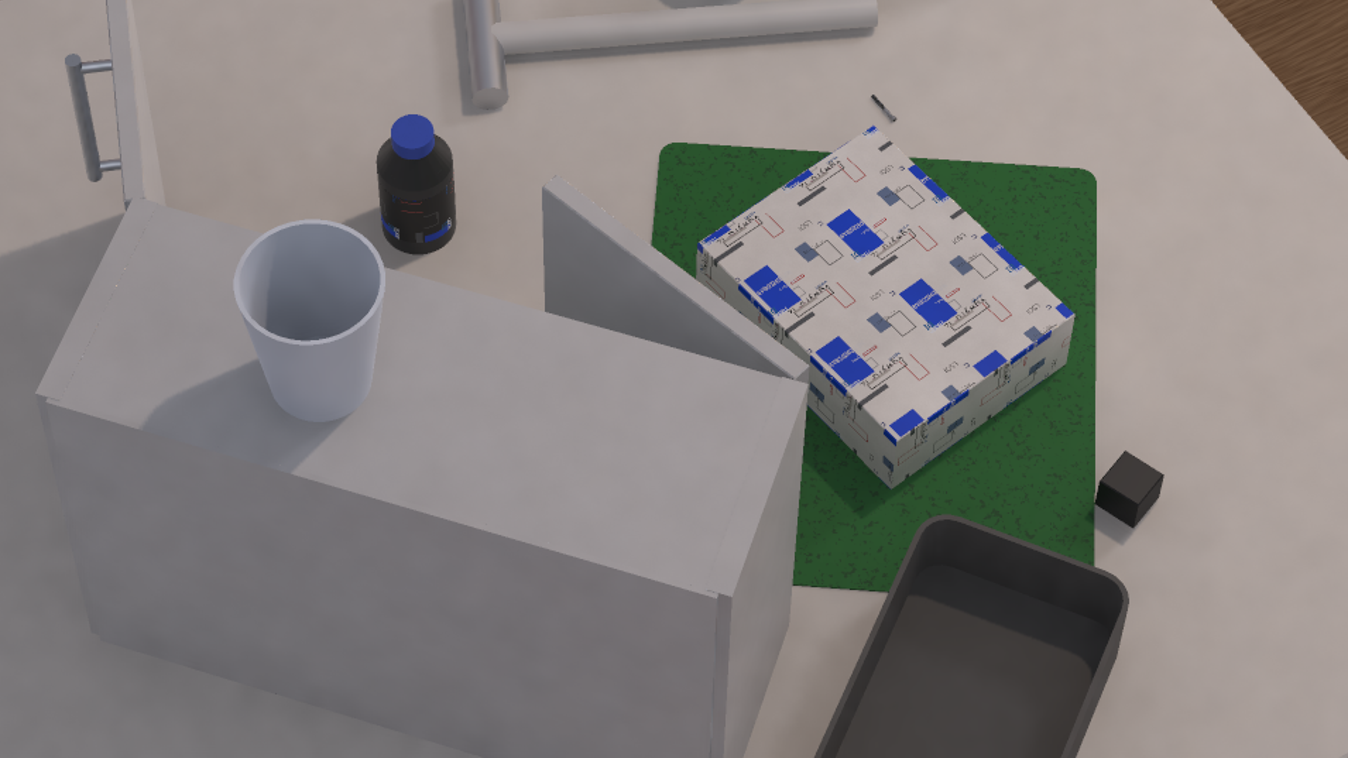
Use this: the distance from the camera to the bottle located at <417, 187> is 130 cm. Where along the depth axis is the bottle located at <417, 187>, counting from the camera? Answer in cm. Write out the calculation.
Distance ≈ 130.0 cm (given)
Answer: 130.0 cm
